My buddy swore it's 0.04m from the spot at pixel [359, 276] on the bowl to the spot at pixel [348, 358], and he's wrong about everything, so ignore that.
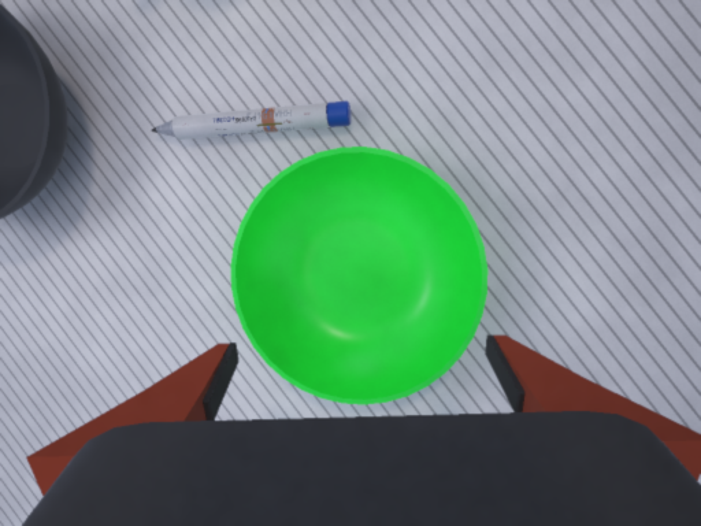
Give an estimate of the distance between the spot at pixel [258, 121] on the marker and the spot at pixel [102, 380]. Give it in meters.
The vector from the spot at pixel [258, 121] on the marker to the spot at pixel [102, 380] has a length of 0.217m.
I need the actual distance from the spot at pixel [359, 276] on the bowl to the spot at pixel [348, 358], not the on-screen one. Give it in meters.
The straight-line distance between the spot at pixel [359, 276] on the bowl and the spot at pixel [348, 358] is 0.051m.
